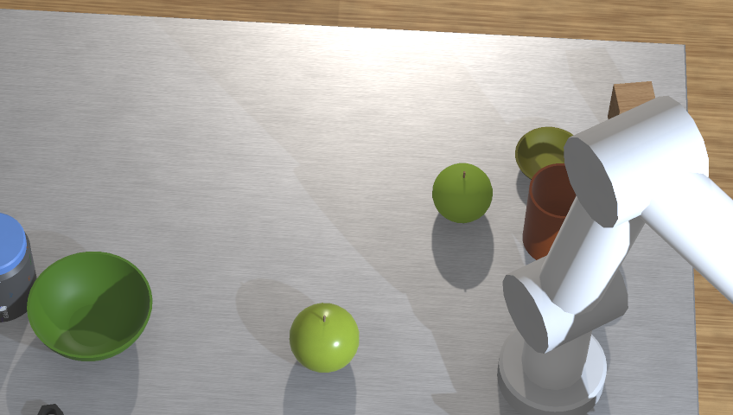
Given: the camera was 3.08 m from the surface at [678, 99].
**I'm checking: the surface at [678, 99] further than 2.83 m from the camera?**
Yes.

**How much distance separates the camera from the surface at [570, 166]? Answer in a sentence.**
The camera is 2.33 m from the surface at [570, 166].

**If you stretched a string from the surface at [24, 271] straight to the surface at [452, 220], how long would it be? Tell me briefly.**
Straight line: 0.57 m.

